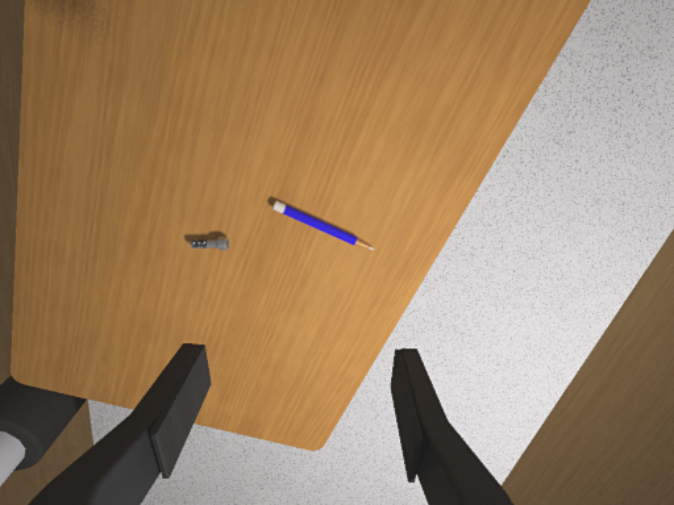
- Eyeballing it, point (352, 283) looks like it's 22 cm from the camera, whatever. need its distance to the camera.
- about 32.5 cm
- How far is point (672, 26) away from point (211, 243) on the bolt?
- about 39.2 cm
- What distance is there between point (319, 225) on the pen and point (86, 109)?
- about 19.6 cm
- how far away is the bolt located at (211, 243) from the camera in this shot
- about 29.1 cm
